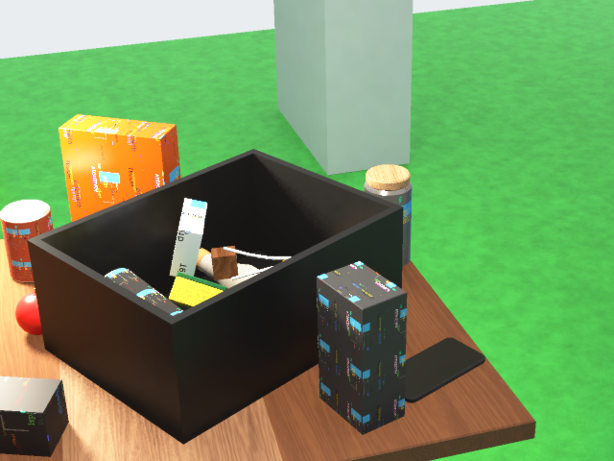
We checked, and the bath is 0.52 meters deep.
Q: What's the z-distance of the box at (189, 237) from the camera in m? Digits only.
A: 1.42
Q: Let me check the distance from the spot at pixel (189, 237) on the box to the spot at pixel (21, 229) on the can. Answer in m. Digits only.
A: 0.32
